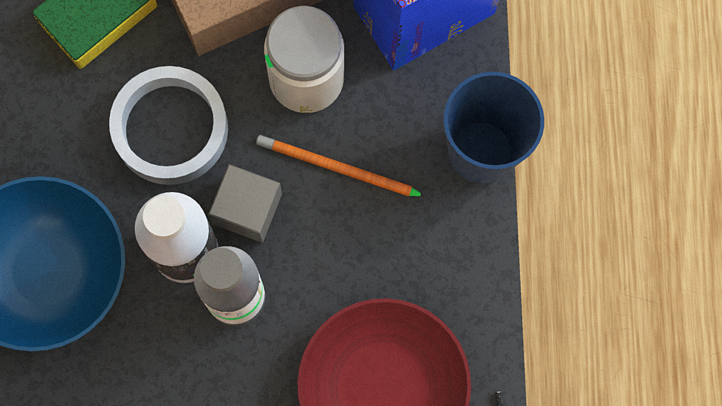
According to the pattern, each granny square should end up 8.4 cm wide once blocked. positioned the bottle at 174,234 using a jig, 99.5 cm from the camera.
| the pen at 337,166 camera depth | 114.1 cm. |
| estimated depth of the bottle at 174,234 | 99.5 cm. |
